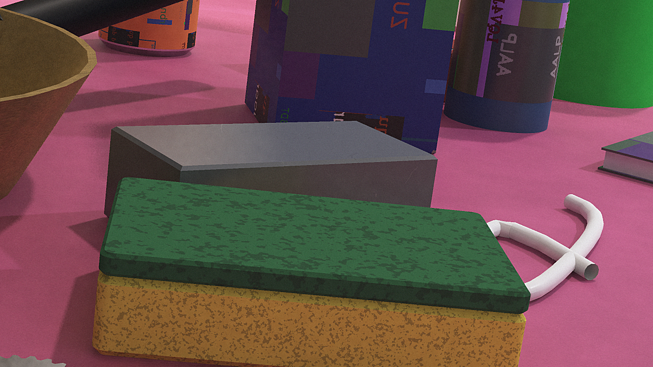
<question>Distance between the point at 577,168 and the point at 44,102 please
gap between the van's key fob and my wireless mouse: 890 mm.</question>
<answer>About 271 mm</answer>
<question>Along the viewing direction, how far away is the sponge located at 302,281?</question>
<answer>About 336 mm</answer>
